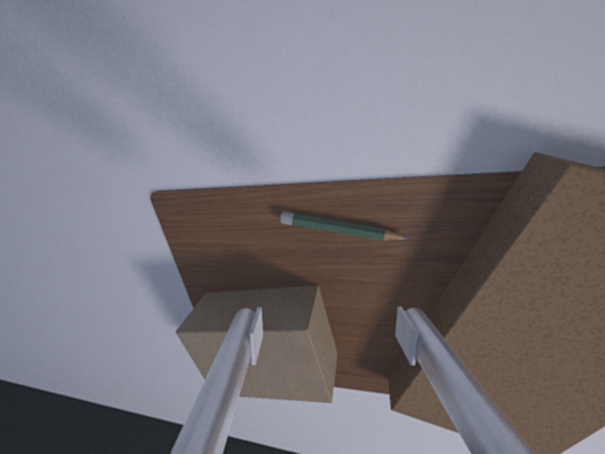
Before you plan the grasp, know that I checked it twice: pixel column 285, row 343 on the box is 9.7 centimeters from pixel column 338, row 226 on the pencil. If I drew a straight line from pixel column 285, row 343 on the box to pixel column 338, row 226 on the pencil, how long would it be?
9.7 centimeters
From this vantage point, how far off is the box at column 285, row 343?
19.4 centimeters
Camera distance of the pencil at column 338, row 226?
18.7 centimeters
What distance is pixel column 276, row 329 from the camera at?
19.1 centimeters
